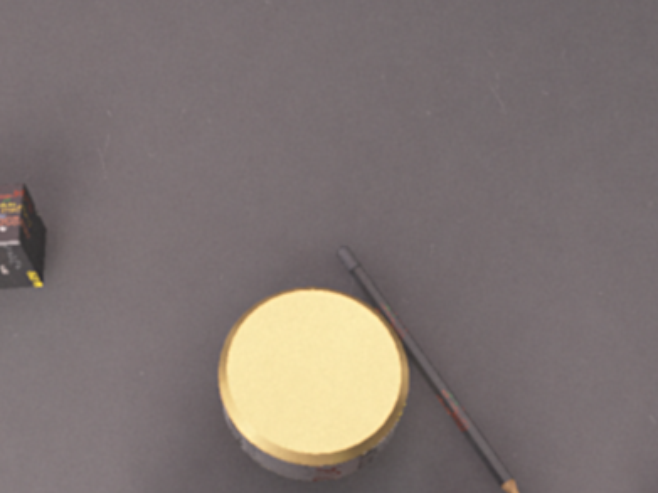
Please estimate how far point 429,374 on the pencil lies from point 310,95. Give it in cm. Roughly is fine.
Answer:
19 cm
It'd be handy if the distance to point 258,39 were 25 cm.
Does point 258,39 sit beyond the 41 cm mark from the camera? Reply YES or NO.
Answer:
YES
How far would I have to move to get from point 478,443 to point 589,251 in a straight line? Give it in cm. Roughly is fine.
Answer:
13 cm
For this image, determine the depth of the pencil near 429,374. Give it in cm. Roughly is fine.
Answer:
39 cm
